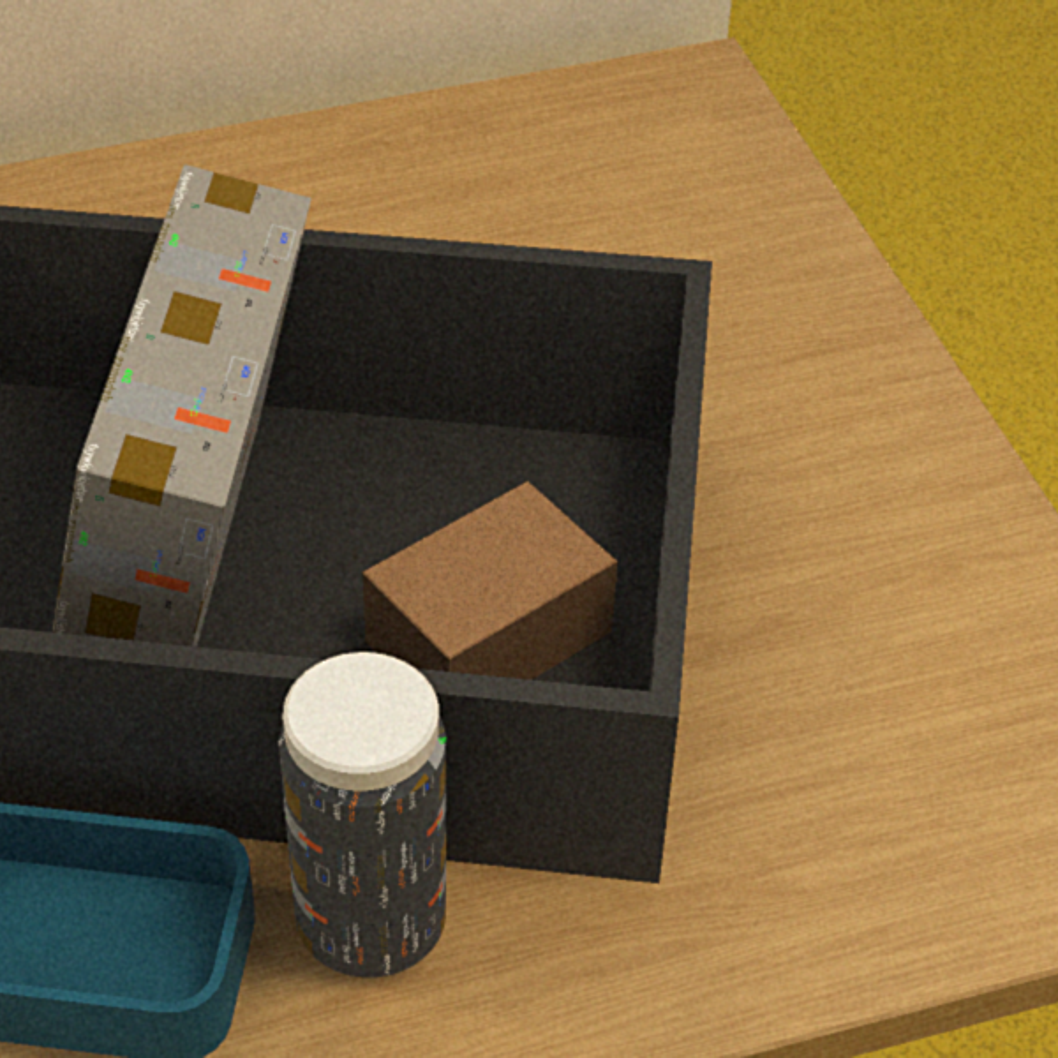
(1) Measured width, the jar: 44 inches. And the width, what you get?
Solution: About 2.6 inches, going by the photo. Is 44 inches a typo?
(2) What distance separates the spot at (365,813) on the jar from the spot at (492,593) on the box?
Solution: roughly 7.9 inches
